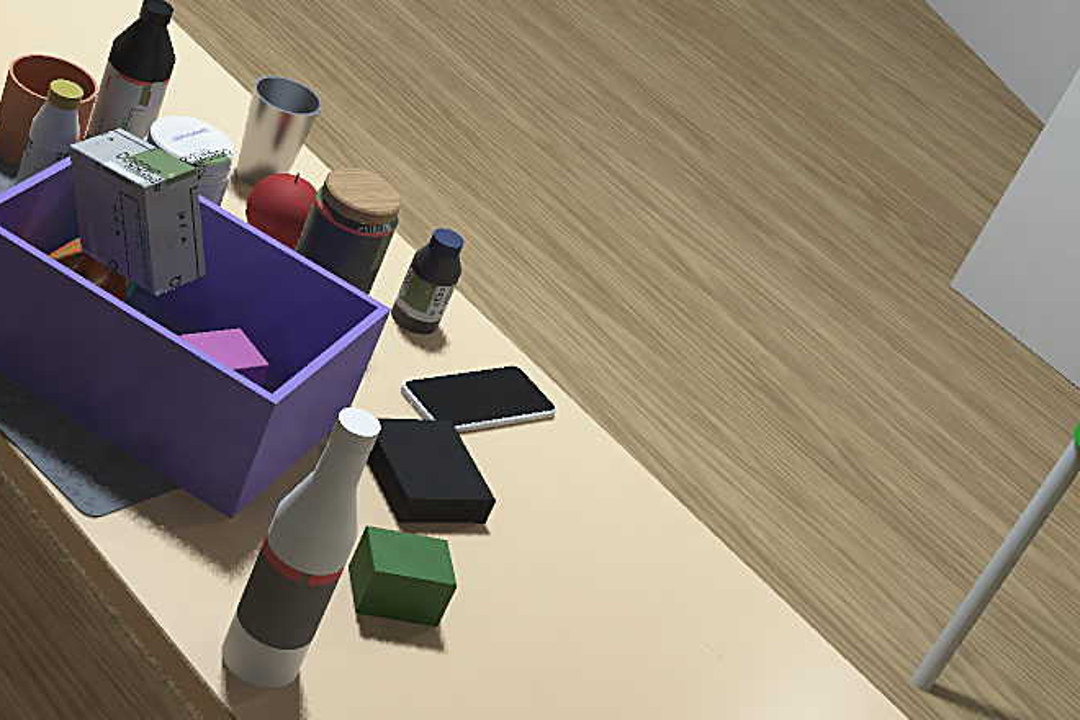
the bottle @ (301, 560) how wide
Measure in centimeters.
6
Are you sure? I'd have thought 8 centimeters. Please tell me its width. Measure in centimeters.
6
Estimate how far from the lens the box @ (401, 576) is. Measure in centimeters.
162
